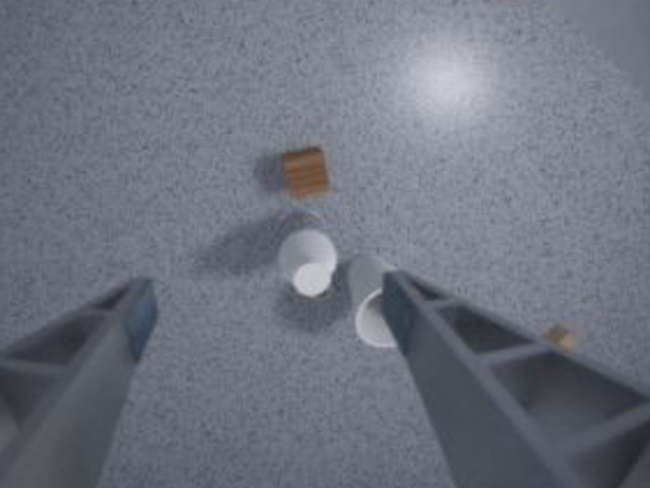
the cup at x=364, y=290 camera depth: 39cm
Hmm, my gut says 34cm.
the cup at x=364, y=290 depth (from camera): 39cm
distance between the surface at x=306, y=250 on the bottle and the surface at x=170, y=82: 21.4cm
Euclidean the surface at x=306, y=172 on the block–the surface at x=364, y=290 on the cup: 12.4cm
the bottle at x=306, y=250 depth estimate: 34.8cm
